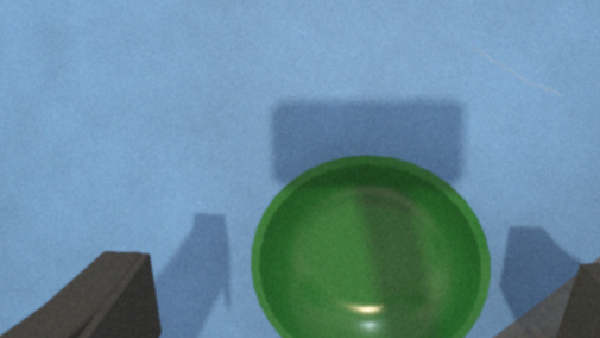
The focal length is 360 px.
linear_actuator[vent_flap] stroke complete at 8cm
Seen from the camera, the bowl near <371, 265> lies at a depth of 14cm.
